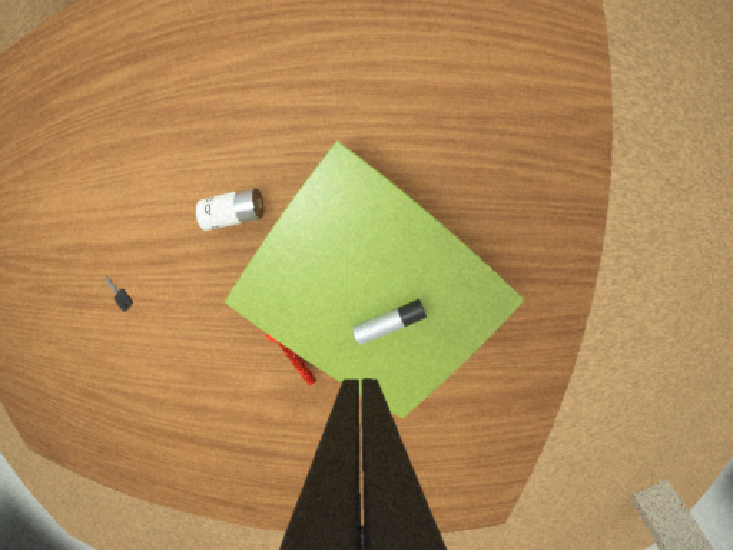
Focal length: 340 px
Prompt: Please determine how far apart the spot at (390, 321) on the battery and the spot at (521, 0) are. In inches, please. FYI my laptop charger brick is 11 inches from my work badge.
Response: 11.5 inches.

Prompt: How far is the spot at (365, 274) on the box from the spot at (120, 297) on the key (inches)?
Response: 10.5 inches.

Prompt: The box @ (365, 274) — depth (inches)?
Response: 8.8 inches.

